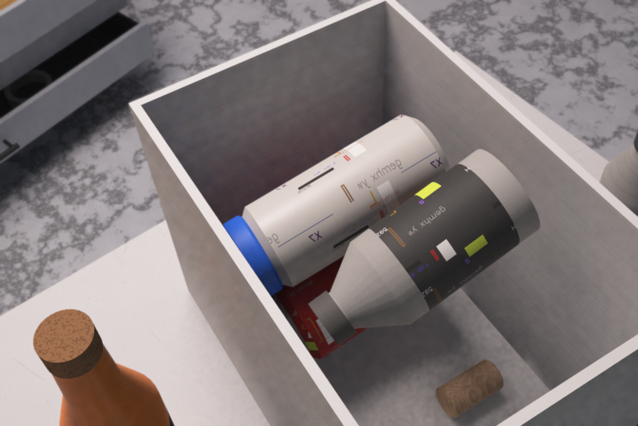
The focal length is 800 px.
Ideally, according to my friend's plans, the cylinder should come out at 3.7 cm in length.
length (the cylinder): 5 cm
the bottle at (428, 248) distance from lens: 43.7 cm
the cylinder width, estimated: 2.4 cm
